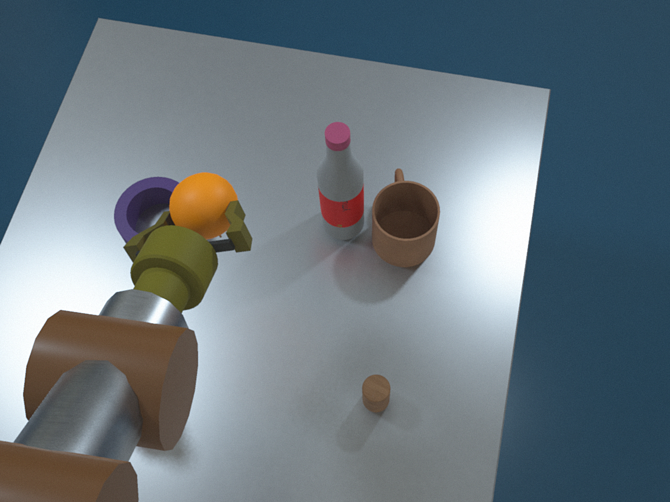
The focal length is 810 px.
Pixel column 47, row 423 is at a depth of 0.574 meters.
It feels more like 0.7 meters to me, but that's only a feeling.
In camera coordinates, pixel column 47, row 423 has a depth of 0.574 meters.
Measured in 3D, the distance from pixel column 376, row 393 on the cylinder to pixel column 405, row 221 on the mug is 0.271 meters.
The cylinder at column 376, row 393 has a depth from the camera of 0.996 meters.
